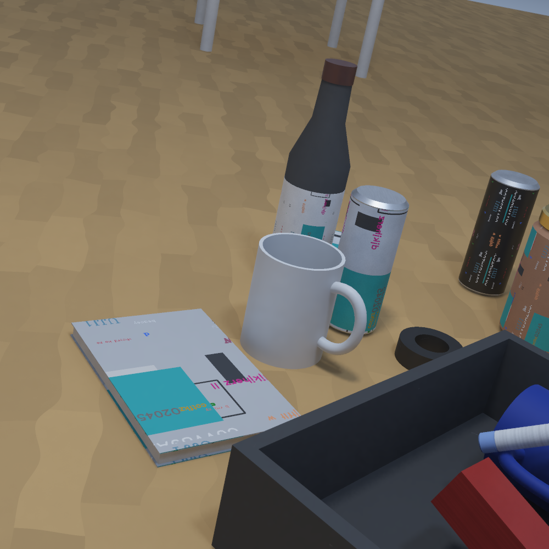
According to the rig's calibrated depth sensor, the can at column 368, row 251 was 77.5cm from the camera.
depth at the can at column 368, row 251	77.5cm
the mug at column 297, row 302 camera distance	70.8cm
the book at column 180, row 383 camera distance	66cm
